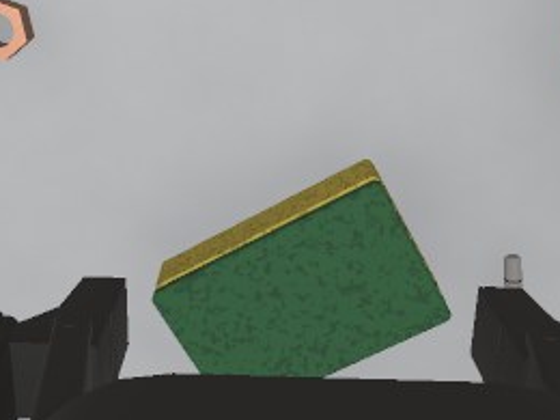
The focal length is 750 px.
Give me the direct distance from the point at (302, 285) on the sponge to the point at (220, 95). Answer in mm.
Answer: 75
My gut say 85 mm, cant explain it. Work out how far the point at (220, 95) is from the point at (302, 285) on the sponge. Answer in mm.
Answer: 75
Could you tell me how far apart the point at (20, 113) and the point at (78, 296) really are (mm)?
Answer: 147
